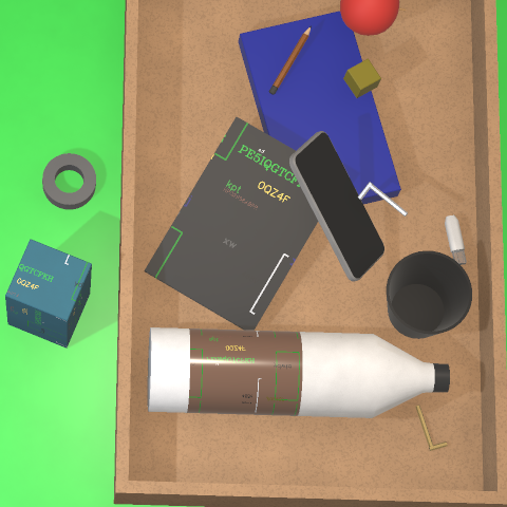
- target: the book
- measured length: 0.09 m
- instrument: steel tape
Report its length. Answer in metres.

0.09 m

